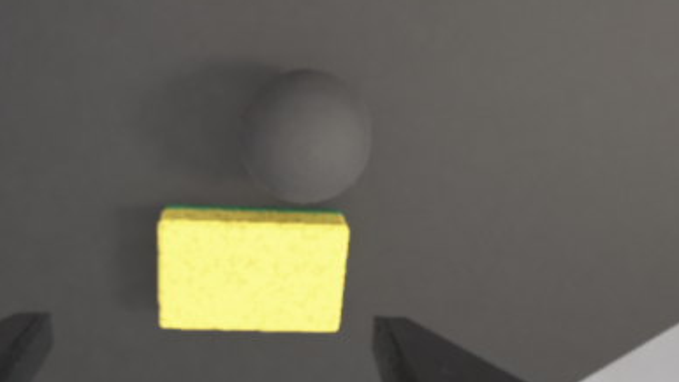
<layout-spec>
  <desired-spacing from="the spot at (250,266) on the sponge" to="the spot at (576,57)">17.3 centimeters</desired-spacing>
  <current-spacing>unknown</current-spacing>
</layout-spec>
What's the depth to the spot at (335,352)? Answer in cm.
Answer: 33.1
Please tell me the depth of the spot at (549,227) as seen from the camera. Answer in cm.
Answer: 32.3
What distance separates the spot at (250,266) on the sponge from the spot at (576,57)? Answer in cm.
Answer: 18
